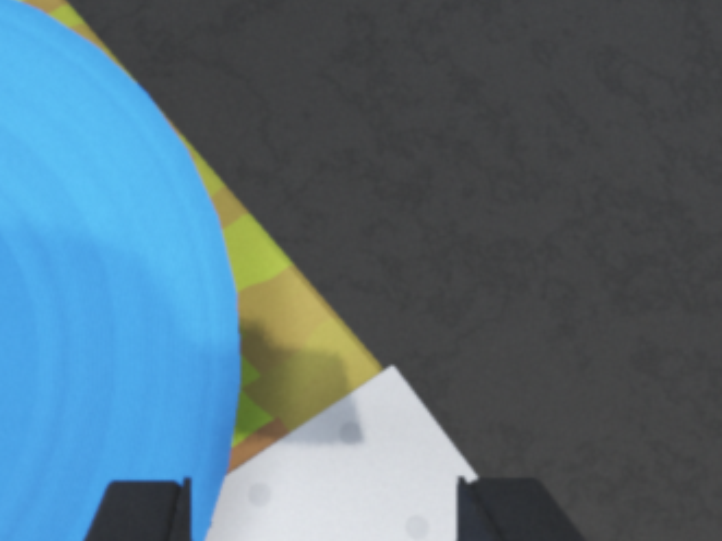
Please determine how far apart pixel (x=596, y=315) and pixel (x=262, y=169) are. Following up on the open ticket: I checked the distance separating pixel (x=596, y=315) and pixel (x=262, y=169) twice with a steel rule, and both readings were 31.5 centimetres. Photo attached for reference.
31.5 centimetres.

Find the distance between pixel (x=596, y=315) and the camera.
Roughly 83.9 centimetres.

